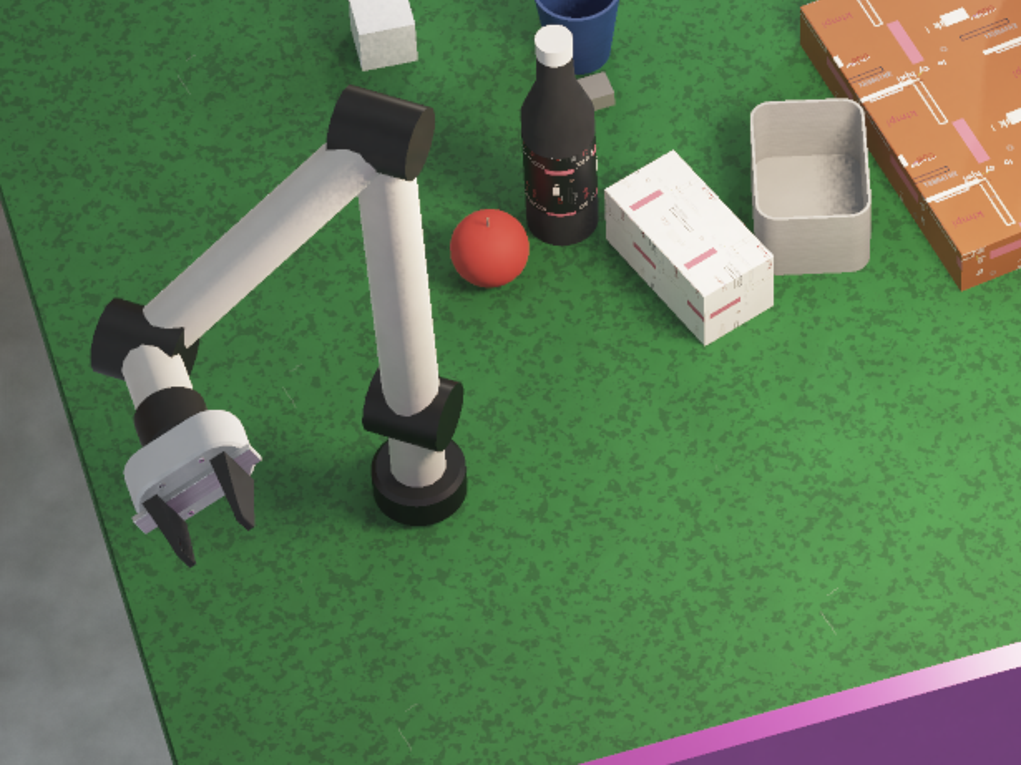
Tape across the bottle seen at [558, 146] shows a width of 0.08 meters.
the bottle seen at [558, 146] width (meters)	0.08
